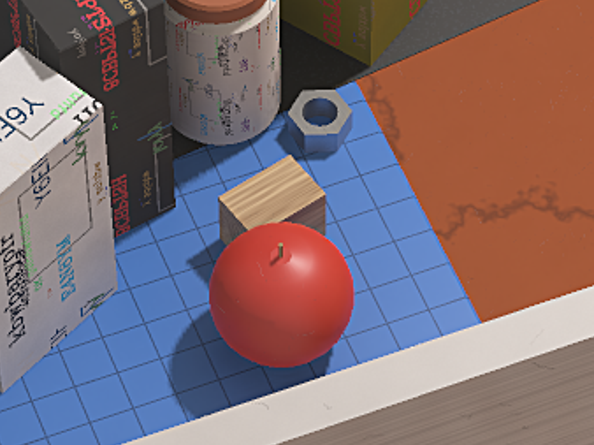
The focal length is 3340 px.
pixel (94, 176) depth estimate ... 69.2in
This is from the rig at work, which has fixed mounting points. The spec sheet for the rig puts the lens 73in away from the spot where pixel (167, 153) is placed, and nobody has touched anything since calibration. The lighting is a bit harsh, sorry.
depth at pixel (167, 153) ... 73in
